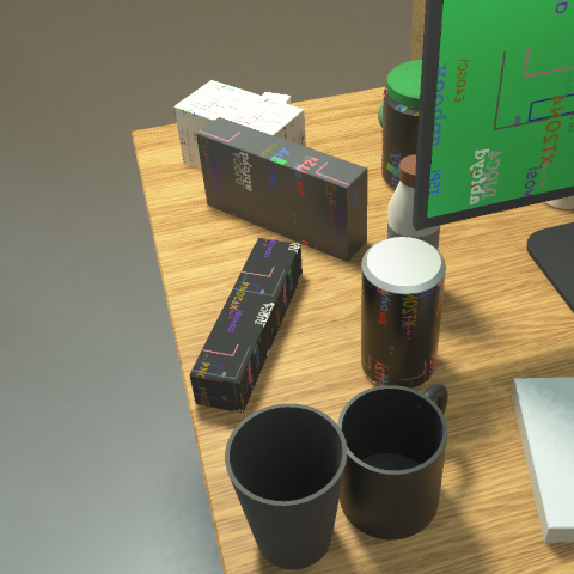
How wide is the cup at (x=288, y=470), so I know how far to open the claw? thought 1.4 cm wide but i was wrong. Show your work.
Depth: about 53.7 cm
Endpoints: (229, 474), (338, 495)
Size in the image = sqrt((338 - 229)^2 + (495 - 474)^2) = 111 px
Focal length: about 820 px
True size = depth * size in the image / focal length = 53.7 * 111 / 820 = 7.3 cm
